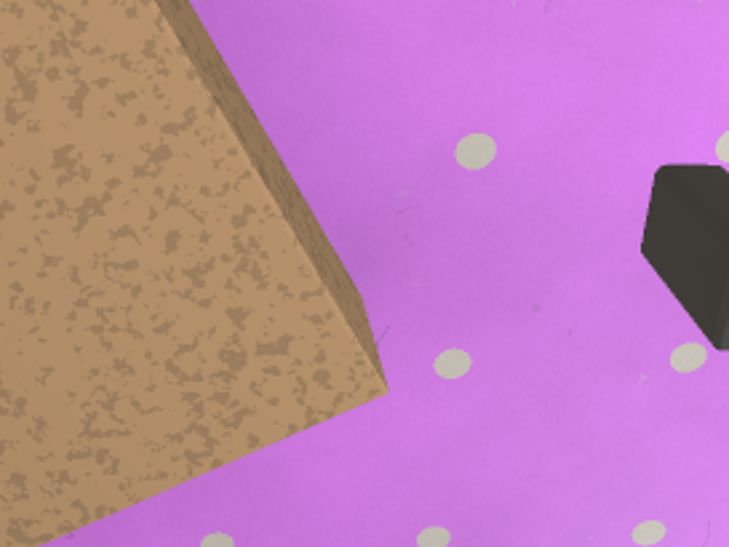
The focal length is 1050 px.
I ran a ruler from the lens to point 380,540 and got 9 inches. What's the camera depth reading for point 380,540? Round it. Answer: 9 inches
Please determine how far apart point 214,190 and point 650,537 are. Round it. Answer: approx. 5 inches
